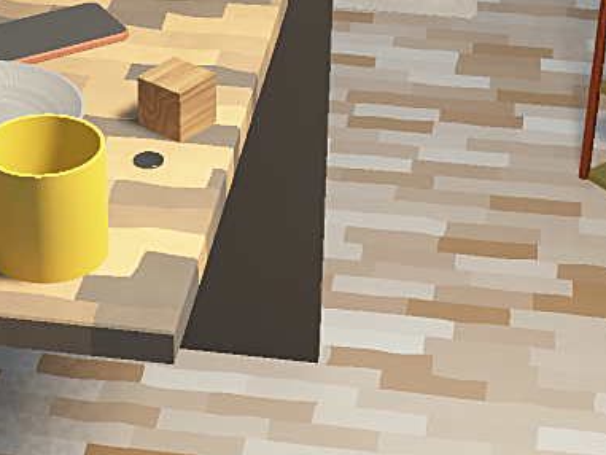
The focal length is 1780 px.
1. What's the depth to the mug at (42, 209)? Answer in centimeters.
126 cm or so.
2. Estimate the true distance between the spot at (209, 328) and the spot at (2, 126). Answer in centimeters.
It comes to 112 cm.
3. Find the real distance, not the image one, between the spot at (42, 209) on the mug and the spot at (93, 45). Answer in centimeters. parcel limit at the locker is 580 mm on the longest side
I get 37 cm.
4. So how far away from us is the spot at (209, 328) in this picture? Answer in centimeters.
The depth is 240 cm.
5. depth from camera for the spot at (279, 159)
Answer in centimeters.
Its depth is about 224 cm.
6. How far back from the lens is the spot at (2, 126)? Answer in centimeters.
It's roughly 131 cm from the lens.
